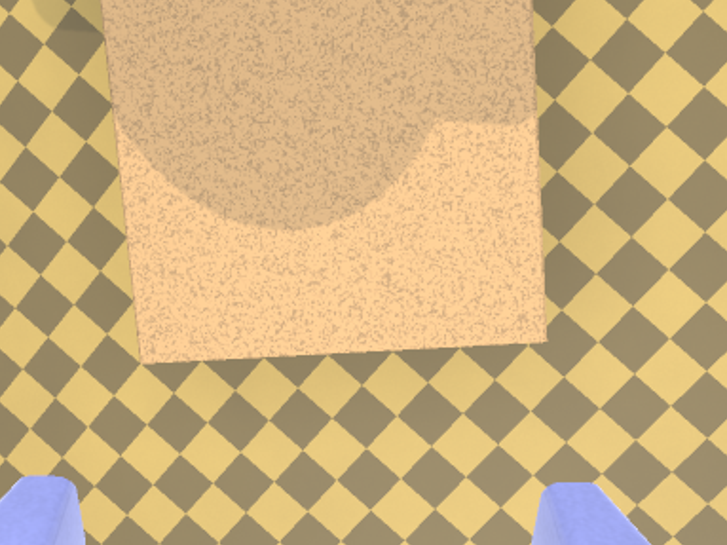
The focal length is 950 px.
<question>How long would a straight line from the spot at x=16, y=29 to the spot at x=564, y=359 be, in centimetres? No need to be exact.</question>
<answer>19 centimeters</answer>
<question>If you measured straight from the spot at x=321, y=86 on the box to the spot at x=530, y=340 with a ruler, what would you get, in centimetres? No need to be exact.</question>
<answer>9 centimeters</answer>
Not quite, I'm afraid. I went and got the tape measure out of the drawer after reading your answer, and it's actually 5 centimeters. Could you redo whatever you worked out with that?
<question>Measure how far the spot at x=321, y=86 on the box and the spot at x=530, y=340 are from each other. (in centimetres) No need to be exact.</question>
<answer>5 centimeters</answer>
